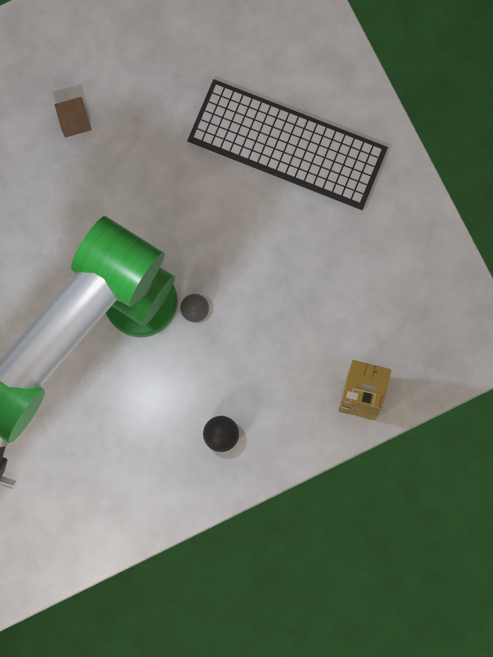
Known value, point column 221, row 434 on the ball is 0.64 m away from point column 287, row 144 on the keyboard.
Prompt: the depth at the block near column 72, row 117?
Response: 3.47 m

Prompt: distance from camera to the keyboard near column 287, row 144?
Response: 3.49 m

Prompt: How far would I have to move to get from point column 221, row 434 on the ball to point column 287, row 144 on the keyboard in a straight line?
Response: 0.64 m

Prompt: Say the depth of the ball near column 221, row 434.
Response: 3.34 m

